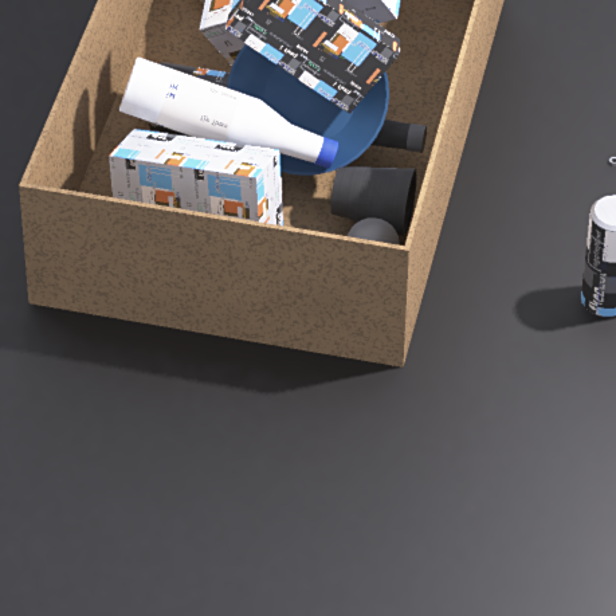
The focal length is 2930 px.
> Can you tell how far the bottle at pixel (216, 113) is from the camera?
3.09 meters
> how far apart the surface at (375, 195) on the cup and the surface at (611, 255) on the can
0.27 meters
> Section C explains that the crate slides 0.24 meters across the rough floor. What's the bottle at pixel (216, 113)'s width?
0.05 meters
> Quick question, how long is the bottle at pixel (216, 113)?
0.23 meters
